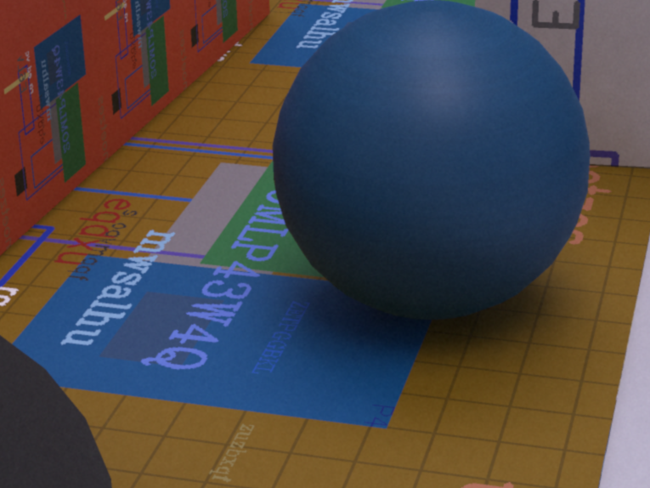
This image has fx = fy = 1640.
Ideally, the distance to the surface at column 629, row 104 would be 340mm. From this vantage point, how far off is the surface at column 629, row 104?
412mm
